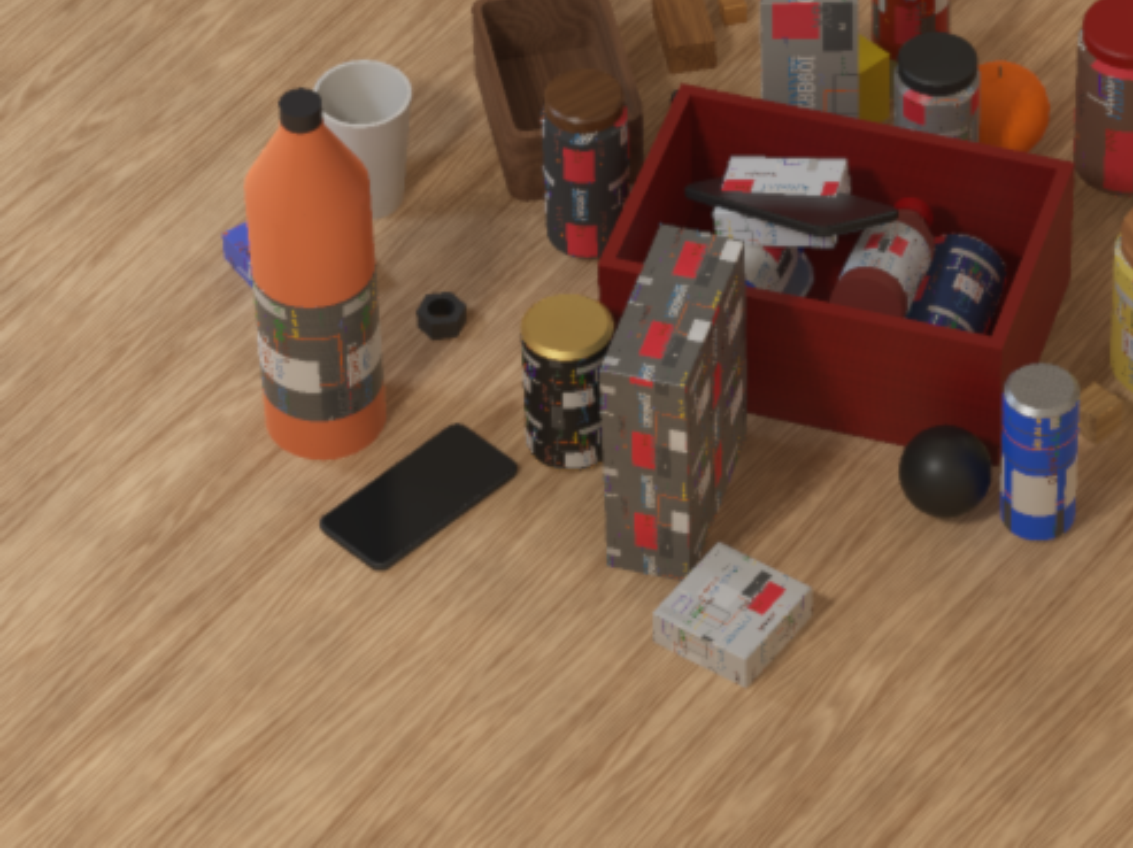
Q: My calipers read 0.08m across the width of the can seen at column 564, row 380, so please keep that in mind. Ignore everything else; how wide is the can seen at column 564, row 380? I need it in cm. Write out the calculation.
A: Actual span: about 8.0 cm (as stated)
There's nothing to calculate: the width is 8.0 cm.
